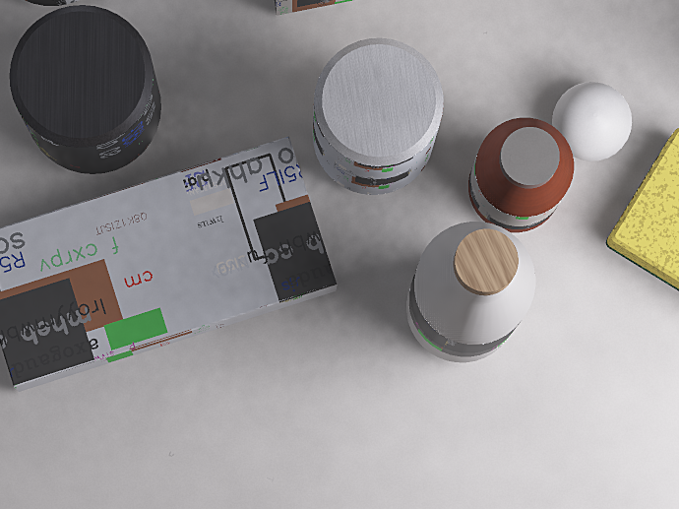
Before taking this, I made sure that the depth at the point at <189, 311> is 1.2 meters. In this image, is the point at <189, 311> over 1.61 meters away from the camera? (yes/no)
no
